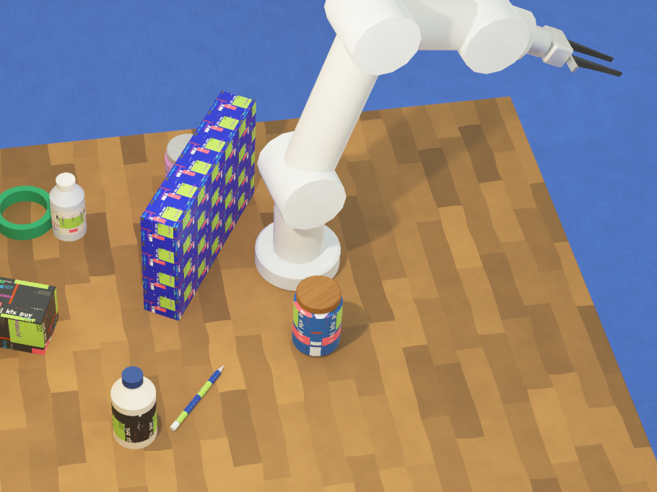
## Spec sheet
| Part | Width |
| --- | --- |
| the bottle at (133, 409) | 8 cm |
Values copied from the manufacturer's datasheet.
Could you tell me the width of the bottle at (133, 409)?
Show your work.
Physical size ≈ 8.0 cm (your figure)
Answer: 8.0 cm
